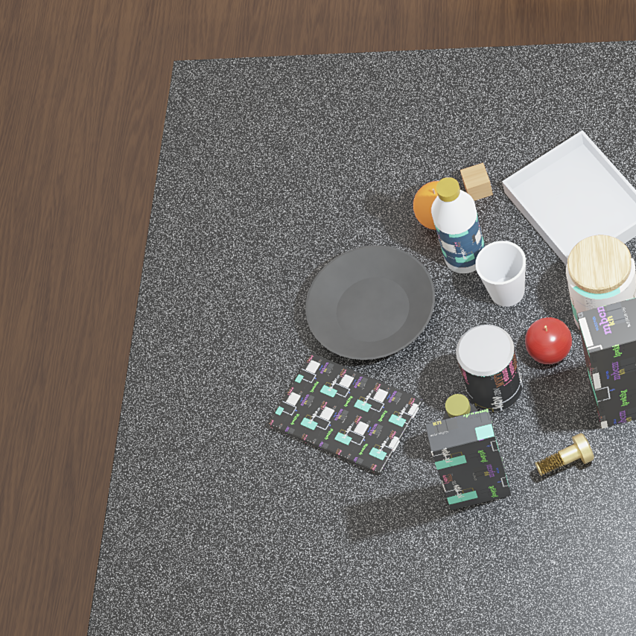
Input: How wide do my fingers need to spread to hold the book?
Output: 0.12 meters
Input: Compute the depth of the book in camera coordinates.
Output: 2.63 meters
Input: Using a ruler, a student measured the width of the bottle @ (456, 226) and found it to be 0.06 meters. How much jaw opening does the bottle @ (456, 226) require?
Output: 0.06 meters
